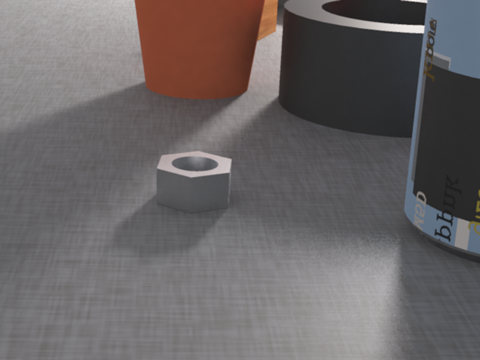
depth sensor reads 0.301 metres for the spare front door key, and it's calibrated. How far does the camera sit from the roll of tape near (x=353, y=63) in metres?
0.424 metres
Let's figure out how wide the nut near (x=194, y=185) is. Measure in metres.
0.026 metres
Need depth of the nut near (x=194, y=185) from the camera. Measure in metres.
0.326 metres
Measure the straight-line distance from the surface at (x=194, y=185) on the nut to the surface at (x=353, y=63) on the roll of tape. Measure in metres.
0.13 metres
